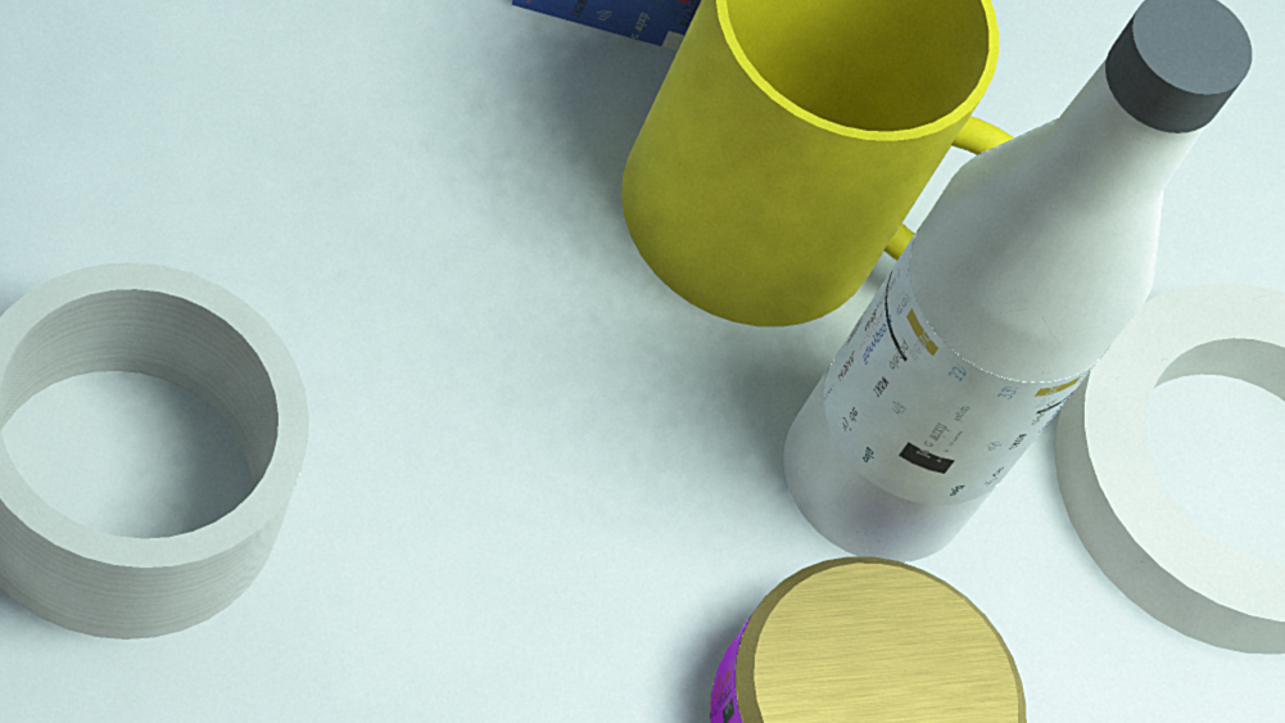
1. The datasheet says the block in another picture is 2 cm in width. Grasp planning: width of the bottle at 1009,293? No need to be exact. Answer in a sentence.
The bottle at 1009,293 has a width of 6 cm.
